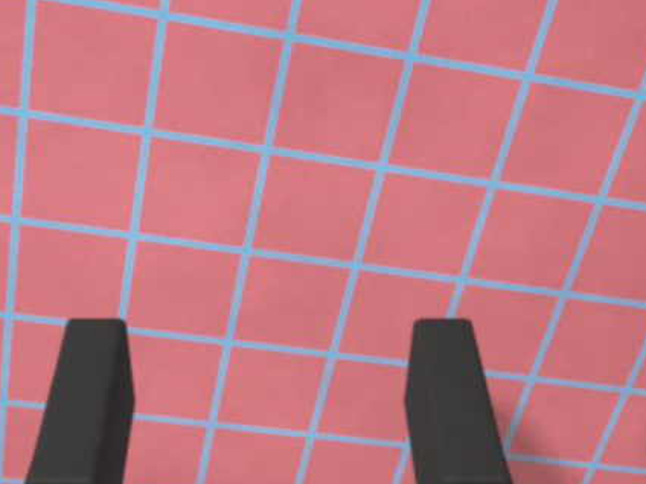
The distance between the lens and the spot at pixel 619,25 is 214 millimeters.
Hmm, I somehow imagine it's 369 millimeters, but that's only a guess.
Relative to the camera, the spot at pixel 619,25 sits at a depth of 214 millimeters.
